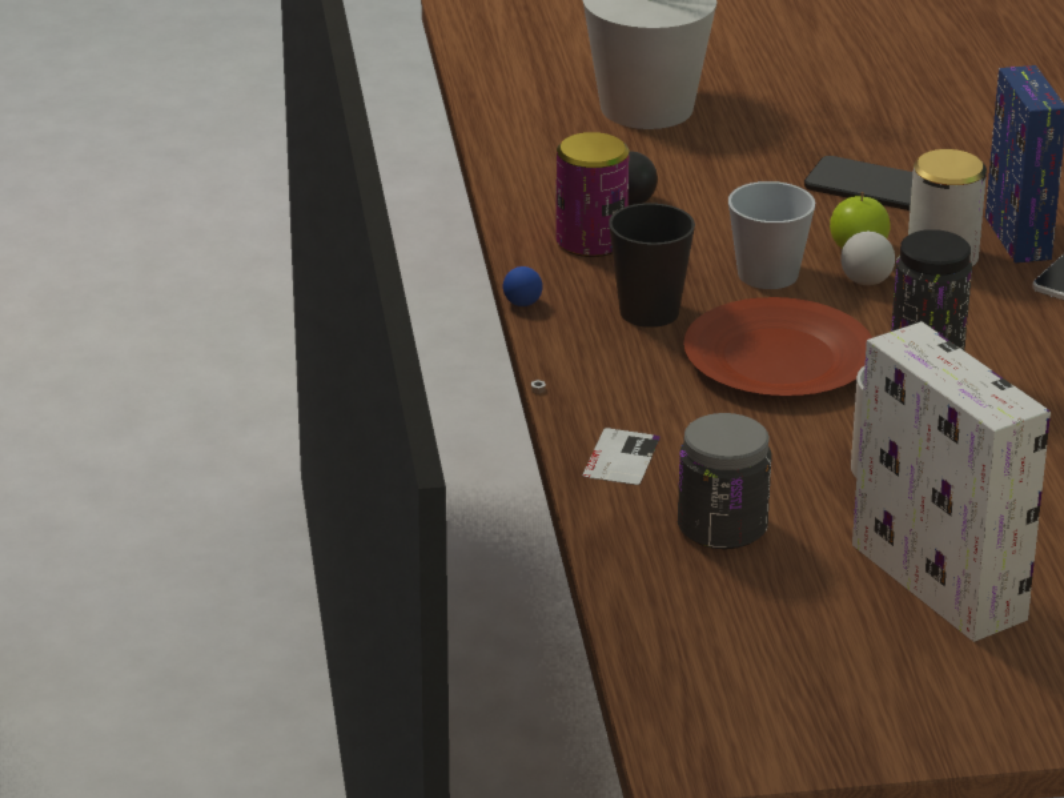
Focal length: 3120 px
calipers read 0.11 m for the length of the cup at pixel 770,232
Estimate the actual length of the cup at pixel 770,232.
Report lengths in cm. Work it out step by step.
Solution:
Actual size = 11.0 cm, as given
There's nothing to calculate: the length is 11.0 cm.
